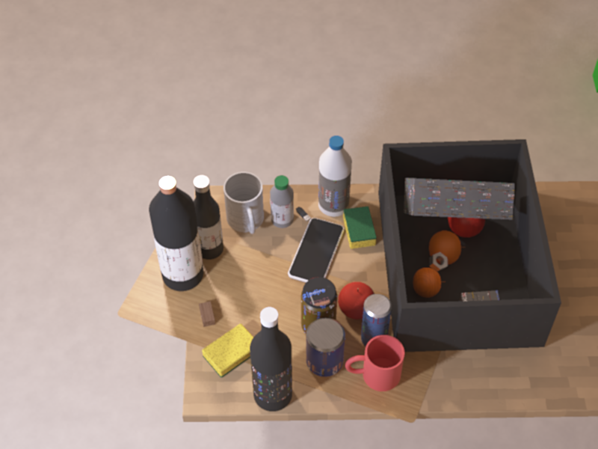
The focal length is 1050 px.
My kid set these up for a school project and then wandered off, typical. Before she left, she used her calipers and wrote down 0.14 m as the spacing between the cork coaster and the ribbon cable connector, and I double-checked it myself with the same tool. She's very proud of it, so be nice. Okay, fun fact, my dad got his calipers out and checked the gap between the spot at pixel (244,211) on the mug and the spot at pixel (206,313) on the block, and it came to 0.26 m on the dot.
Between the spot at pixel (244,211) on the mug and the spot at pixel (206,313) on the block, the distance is 0.26 m.
